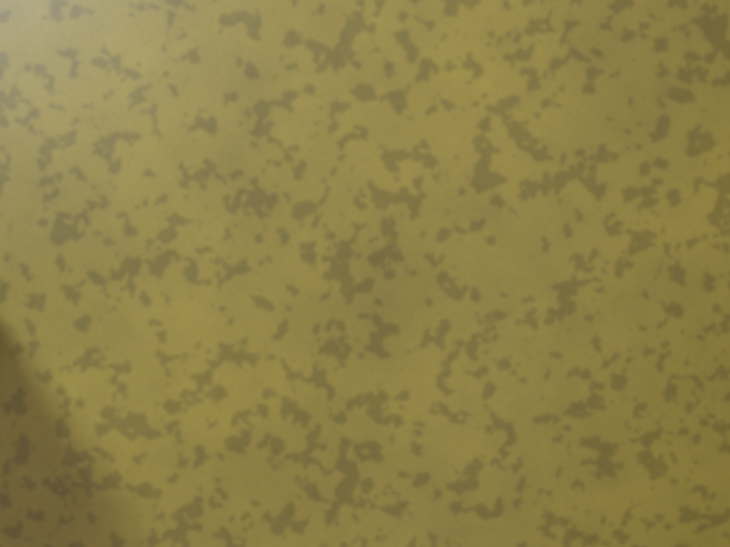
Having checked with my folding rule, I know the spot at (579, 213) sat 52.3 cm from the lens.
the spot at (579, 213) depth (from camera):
52.3 cm
